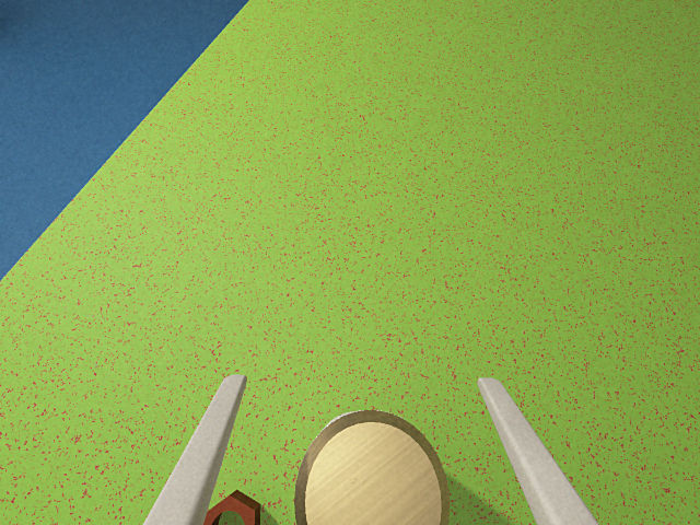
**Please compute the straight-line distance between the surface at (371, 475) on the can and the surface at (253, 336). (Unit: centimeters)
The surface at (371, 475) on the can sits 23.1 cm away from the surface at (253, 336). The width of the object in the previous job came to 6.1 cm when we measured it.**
23.1 cm

